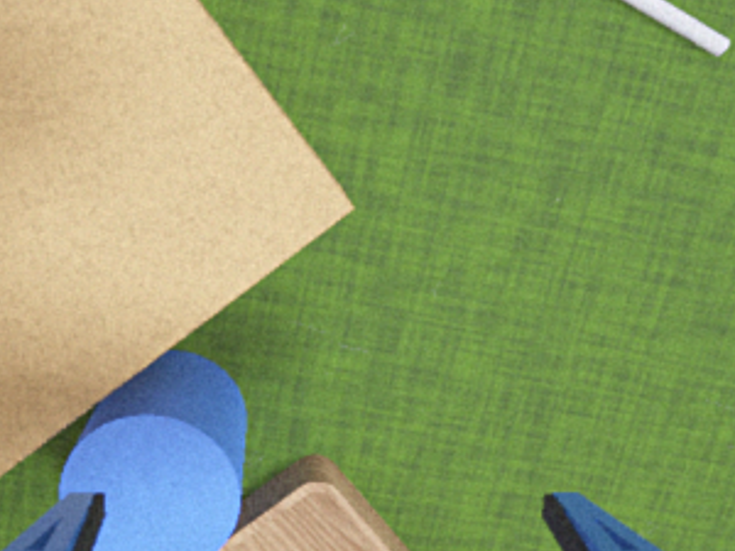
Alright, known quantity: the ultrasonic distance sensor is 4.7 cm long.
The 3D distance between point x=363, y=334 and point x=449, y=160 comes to 7 cm.
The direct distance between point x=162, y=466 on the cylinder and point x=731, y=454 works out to 22.2 cm.
